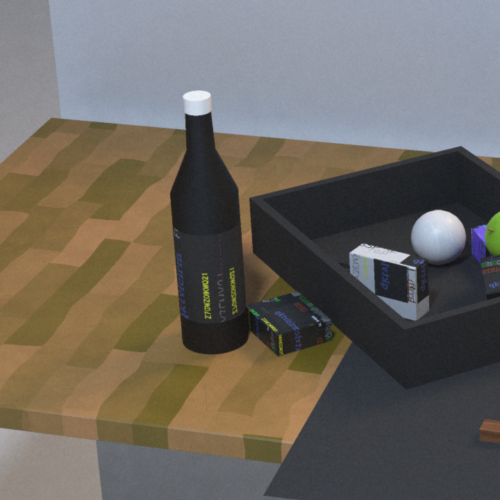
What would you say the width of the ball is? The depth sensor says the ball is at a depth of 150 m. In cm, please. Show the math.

150 m can't be right, so I'll go by the picture.
Depth ≈ 261.6 cm
Endpoints: (411, 237), (465, 237)
Size in the image = 465 − 411 = 54 px
Focal length ≈ 2160 px
True size = depth × size in the image / focal length = 261.6 × 54 / 2160 = 6.5 cm
